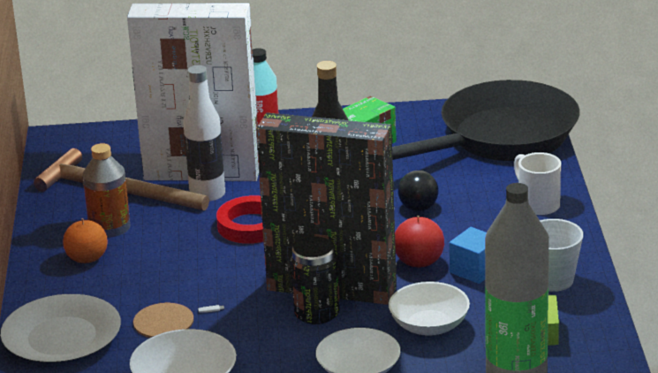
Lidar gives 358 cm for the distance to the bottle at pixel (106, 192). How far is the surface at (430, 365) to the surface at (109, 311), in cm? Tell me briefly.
Between the surface at (430, 365) and the surface at (109, 311), the distance is 55 cm.
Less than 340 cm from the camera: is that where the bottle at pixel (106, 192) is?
No
